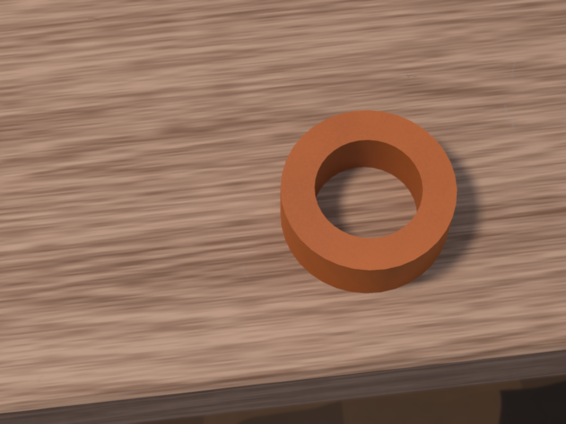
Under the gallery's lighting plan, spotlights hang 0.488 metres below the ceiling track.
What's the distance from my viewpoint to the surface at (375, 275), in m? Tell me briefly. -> Depth: 0.419 metres.
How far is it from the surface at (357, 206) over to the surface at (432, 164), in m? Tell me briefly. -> About 0.029 metres, straight-line.
